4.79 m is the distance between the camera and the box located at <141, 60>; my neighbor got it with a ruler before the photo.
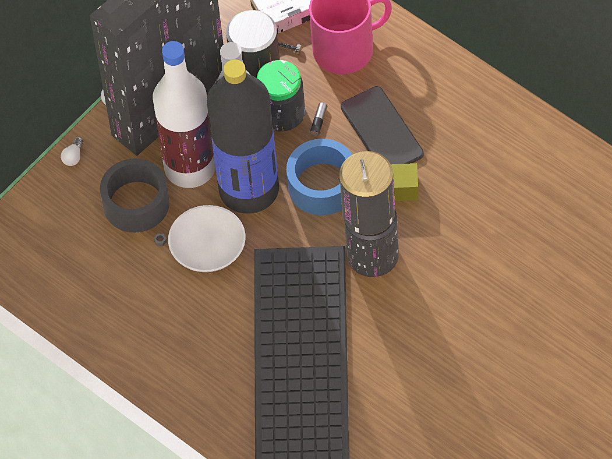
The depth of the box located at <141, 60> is 4.79 m.
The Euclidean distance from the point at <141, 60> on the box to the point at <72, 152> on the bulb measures 0.22 m.
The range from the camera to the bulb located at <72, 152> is 4.93 m.
